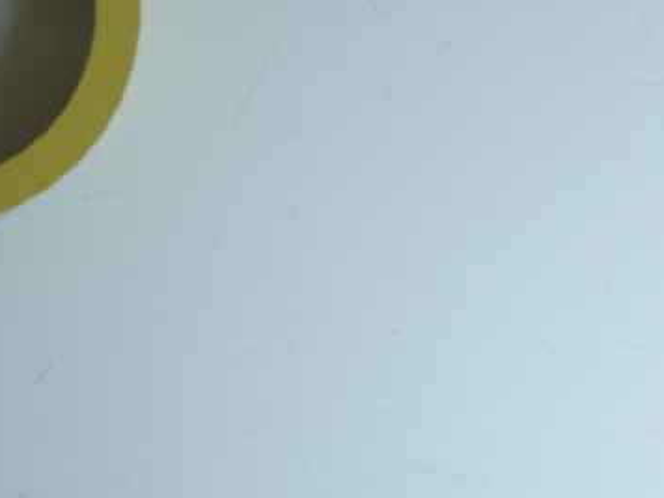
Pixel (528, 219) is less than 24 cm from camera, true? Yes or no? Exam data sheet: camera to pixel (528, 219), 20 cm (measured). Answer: Yes.
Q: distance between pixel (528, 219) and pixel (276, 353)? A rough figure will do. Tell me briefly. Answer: Straight line: 5 cm.
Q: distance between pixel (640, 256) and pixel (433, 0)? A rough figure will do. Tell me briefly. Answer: 6 cm
